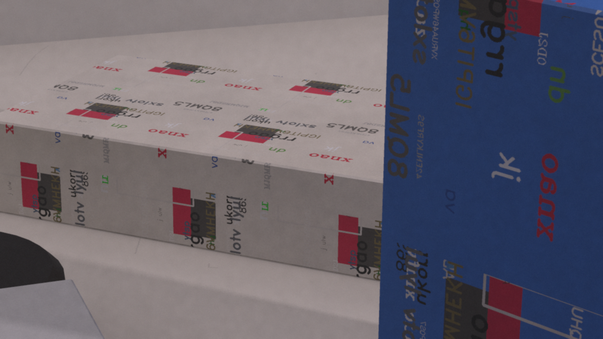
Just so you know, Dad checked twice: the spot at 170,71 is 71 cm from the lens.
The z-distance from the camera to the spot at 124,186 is 62.1 cm.
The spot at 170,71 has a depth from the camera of 71 cm.
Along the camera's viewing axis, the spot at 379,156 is 59.9 cm out.
